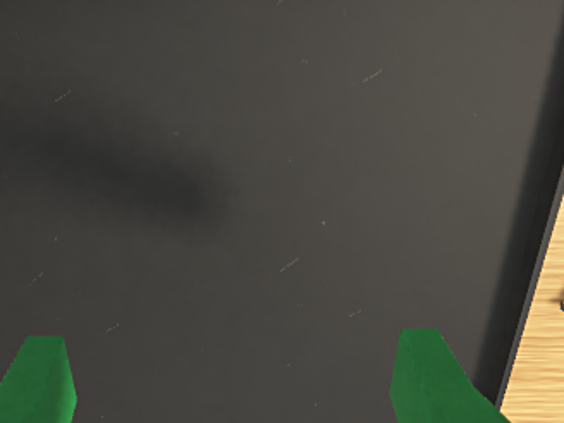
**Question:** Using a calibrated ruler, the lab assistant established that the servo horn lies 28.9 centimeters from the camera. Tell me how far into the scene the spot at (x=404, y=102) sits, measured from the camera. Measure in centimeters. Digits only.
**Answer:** 16.7

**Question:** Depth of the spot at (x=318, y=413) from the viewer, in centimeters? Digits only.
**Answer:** 22.7

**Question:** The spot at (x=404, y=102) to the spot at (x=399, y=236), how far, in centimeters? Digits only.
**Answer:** 4.2

